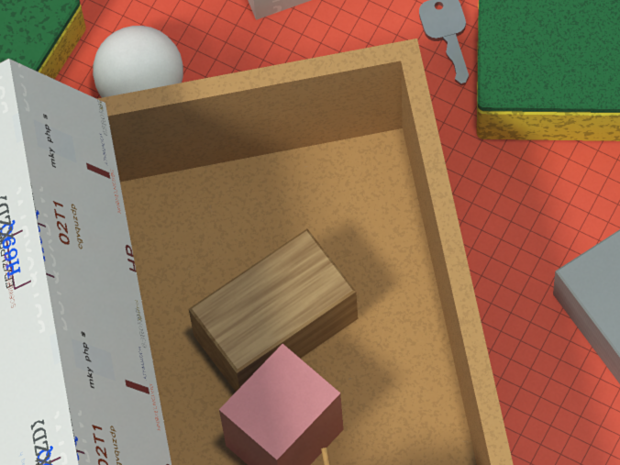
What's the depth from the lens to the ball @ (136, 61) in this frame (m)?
1.42m
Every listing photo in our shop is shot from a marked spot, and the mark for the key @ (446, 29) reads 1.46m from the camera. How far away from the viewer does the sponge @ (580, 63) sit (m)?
1.41m
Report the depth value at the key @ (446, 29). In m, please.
1.46m
